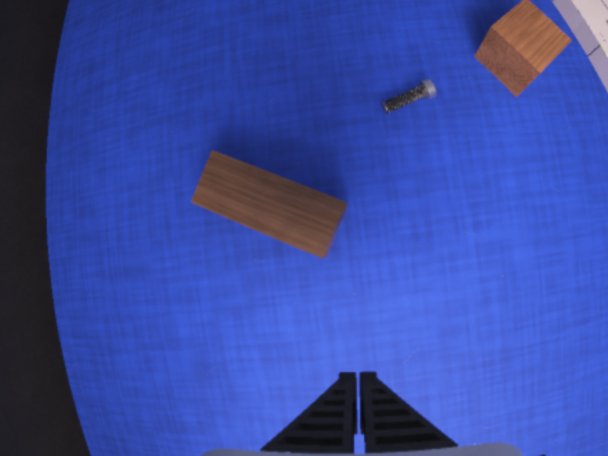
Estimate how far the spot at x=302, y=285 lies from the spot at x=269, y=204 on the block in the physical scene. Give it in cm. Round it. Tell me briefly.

Roughly 6 centimeters.

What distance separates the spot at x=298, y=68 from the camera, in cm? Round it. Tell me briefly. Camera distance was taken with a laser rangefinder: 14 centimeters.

14 centimeters from the camera.

